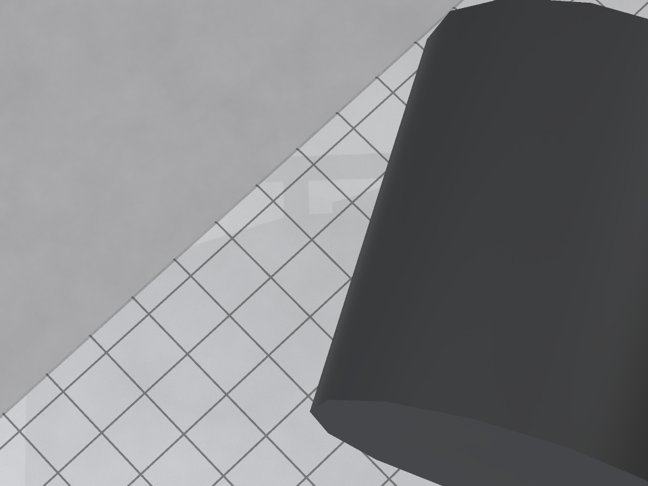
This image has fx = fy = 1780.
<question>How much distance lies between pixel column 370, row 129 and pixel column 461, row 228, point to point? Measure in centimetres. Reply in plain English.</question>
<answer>~62.5 cm</answer>
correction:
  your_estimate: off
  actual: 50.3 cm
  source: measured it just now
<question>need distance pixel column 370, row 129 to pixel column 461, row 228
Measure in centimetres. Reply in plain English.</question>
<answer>50.3 cm</answer>
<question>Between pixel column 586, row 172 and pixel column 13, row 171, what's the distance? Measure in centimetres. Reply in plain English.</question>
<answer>106.4 cm</answer>
